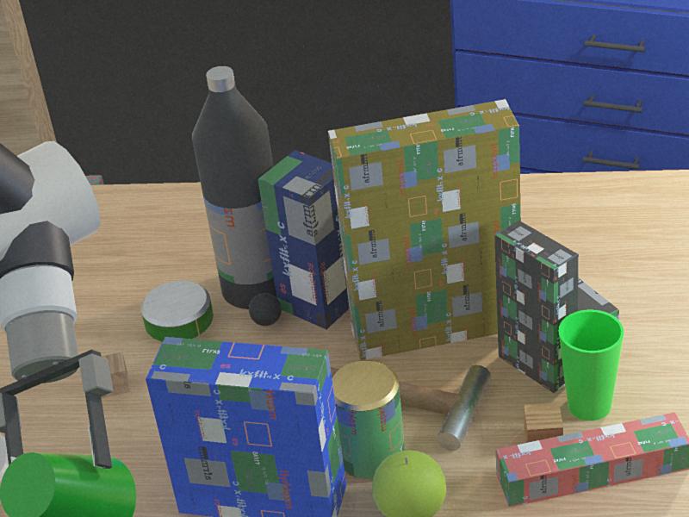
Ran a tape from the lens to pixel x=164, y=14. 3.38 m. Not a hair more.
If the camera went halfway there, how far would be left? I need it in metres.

1.69 m

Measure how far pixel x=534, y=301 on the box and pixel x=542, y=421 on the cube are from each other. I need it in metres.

about 0.1 m

